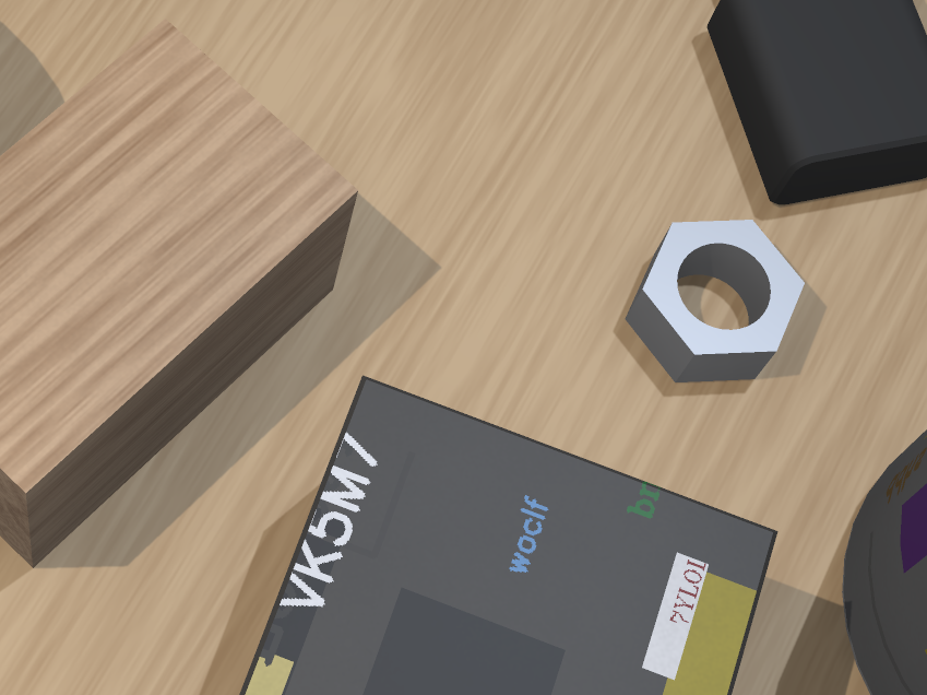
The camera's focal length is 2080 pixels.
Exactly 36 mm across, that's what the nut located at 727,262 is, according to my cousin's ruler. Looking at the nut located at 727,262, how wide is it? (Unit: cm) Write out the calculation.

Real size ≈ 3.6 cm (your figure)
There's nothing to calculate: the width is 3.6 cm.
